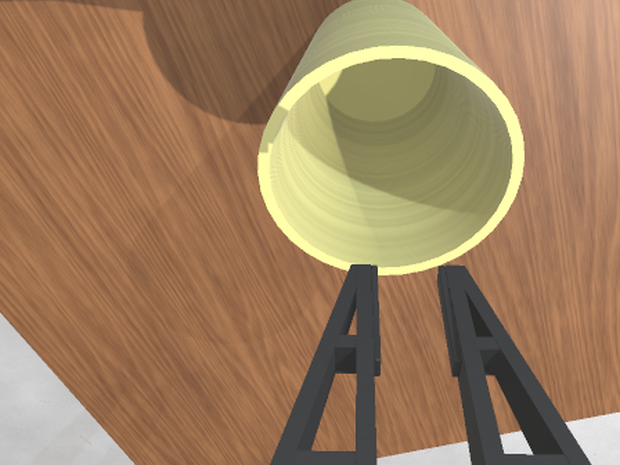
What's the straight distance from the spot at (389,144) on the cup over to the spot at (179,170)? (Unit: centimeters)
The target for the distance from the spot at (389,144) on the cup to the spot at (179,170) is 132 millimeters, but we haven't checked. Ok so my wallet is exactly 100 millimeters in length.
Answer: 8.8 centimeters
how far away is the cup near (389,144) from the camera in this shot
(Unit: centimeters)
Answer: 22 centimeters
